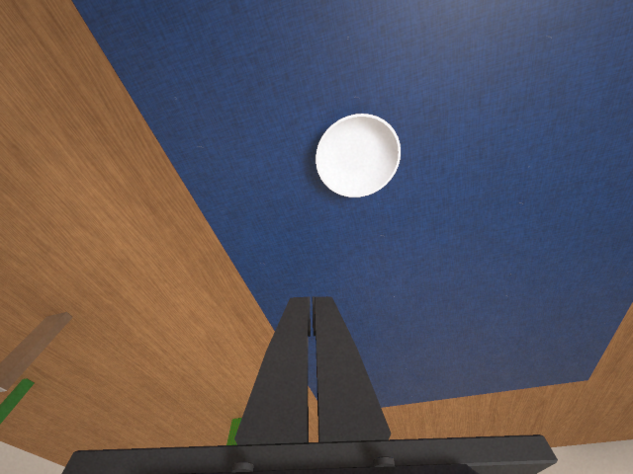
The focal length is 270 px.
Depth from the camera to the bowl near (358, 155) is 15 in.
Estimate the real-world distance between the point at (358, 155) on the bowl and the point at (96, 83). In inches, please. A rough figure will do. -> about 48 in
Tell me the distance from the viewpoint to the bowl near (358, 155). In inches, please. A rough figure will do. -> 15 in
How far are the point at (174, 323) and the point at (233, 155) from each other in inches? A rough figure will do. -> about 73 in
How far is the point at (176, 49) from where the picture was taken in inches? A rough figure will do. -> about 12 in
